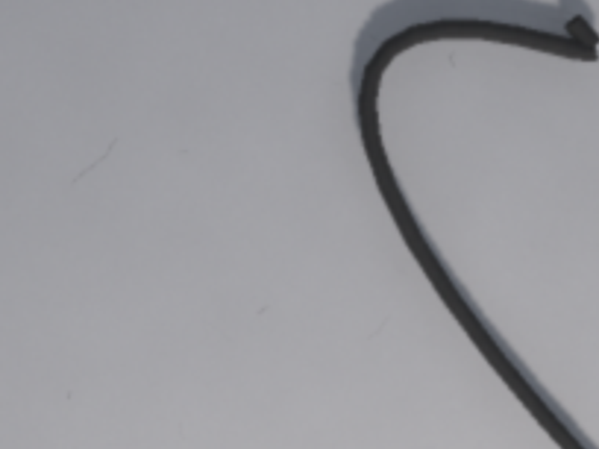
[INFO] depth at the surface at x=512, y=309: 9 inches
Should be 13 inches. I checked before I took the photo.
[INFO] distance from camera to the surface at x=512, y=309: 13 inches
